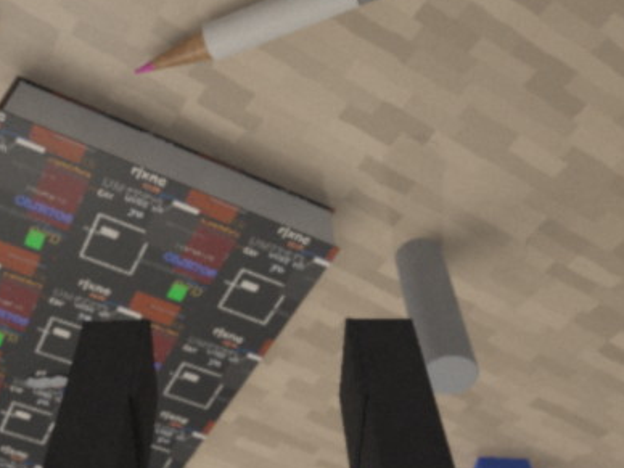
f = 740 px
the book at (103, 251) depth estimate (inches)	13.8
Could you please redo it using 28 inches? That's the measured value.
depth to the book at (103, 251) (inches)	28
